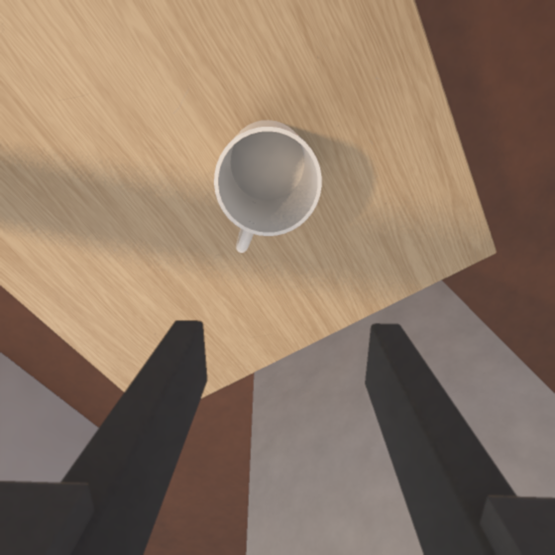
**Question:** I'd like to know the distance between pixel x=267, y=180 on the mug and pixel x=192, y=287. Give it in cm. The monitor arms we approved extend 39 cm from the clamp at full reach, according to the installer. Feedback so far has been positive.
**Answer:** 17

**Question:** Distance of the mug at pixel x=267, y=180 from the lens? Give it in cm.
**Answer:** 36

